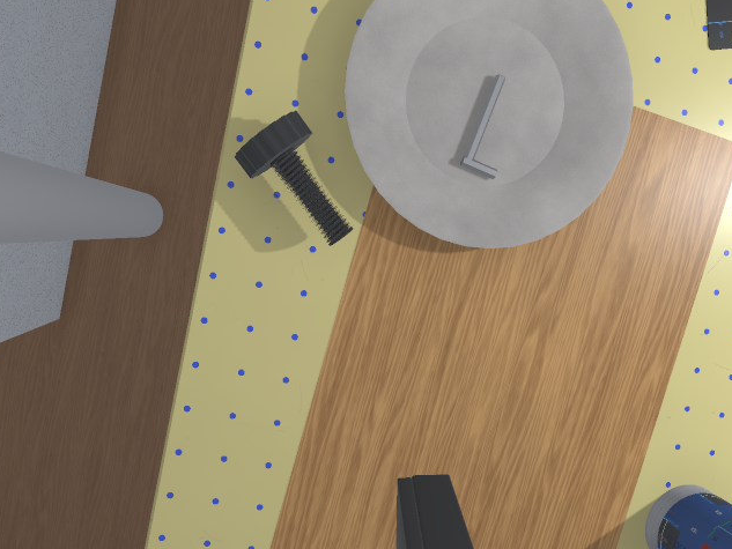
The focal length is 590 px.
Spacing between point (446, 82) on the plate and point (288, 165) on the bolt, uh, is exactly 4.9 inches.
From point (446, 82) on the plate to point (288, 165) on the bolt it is 4.9 inches.
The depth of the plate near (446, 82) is 15.6 inches.
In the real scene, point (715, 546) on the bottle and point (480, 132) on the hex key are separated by 12.4 inches, point to point.
